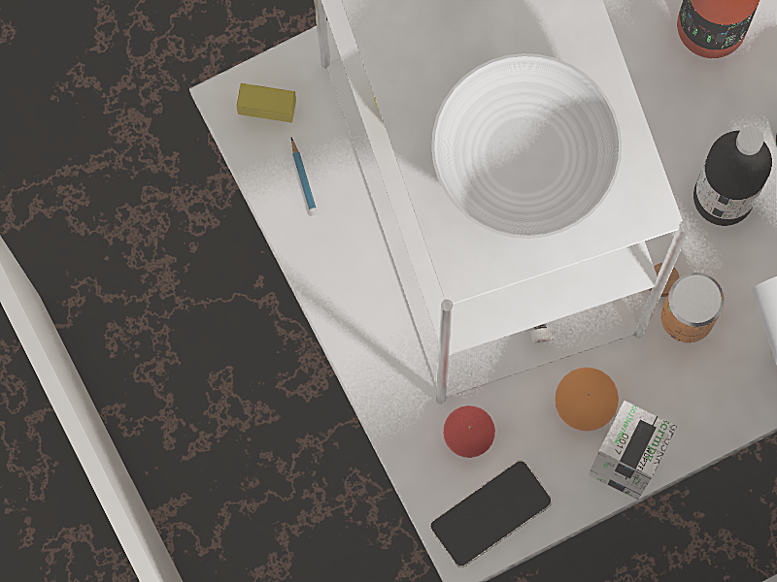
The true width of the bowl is 0.19 m.
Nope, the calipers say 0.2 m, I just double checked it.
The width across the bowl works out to 0.2 m.
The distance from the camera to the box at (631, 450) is 3.65 m.
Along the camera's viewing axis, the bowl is 3.27 m out.
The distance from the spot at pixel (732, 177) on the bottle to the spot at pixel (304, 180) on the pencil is 0.57 m.
